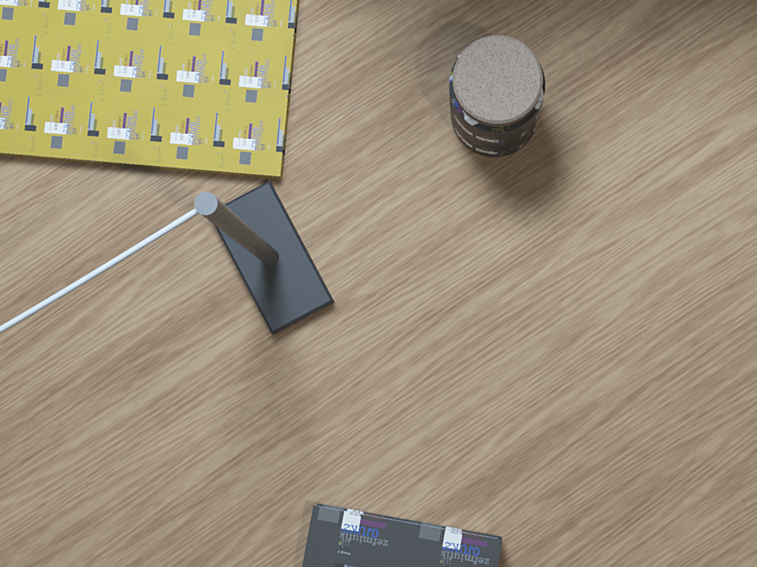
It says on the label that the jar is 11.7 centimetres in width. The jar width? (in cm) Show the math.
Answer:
Actual size ≈ 11.7 cm (as stated)
Answer: 11.7 cm
